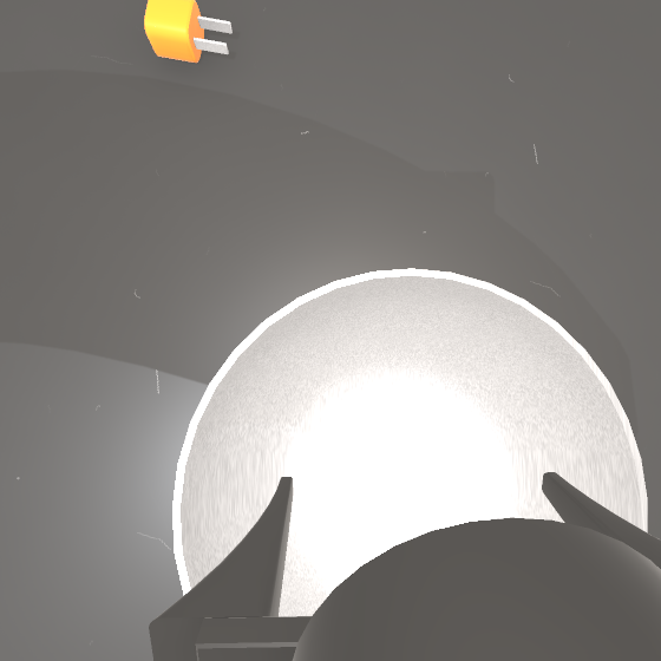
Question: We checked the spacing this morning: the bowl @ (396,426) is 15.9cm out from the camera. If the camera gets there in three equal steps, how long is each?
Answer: 5.3cm

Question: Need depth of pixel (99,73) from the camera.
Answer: 17cm

